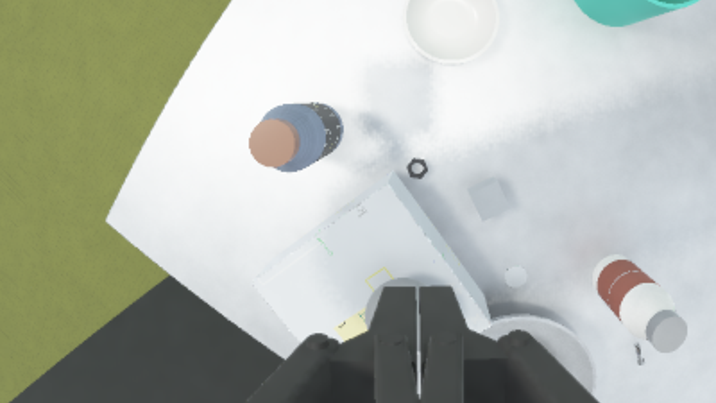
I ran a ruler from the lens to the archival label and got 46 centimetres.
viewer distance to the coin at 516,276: 44 centimetres
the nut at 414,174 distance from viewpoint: 43 centimetres
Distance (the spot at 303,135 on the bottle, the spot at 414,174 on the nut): 13 centimetres
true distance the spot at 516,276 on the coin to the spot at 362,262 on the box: 15 centimetres
